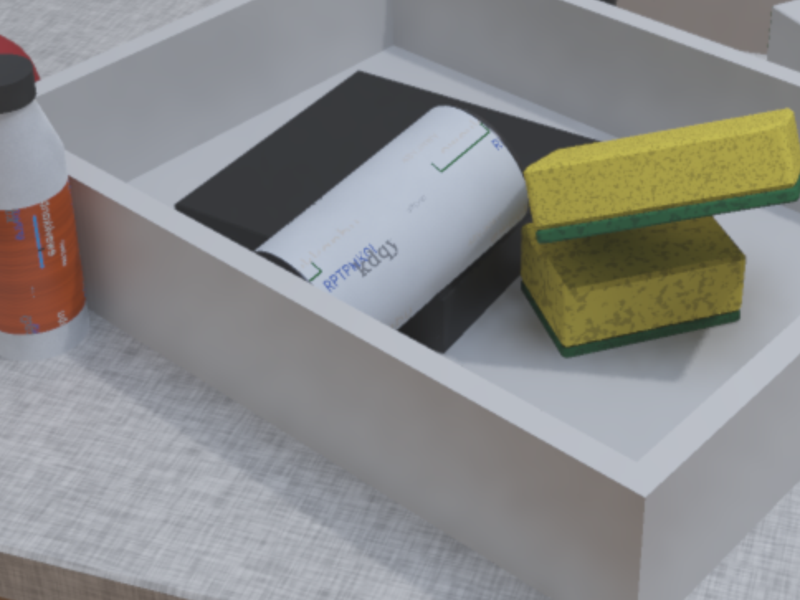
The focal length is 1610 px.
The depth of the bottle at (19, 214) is 69.3 cm.
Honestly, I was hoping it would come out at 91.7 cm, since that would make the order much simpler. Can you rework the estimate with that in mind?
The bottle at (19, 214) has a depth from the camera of 69.3 cm.
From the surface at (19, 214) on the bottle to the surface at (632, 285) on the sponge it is 26.9 cm.
